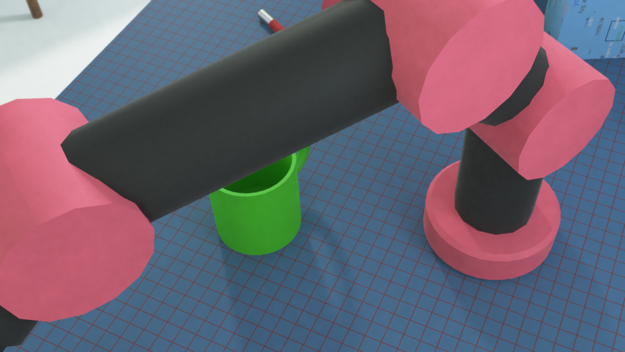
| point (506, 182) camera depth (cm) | 54 |
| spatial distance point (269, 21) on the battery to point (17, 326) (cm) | 51 |
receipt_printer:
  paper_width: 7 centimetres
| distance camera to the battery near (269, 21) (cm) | 82 |
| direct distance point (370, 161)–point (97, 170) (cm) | 36 |
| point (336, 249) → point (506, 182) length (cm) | 16 |
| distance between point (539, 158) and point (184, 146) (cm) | 25 |
